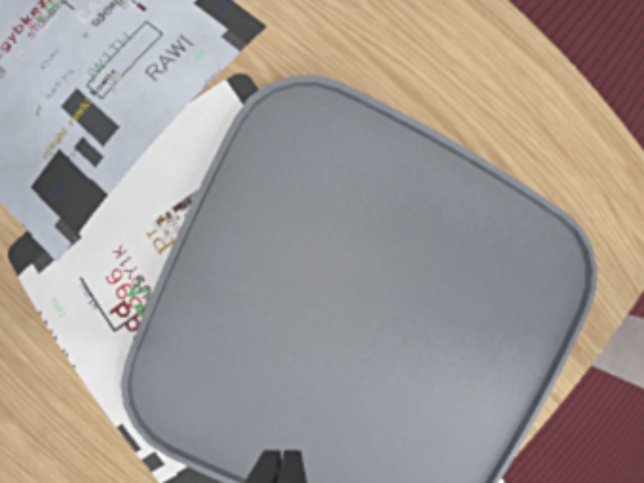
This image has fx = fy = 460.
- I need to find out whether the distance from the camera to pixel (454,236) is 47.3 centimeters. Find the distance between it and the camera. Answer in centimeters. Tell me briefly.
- That's 28.9 centimeters.
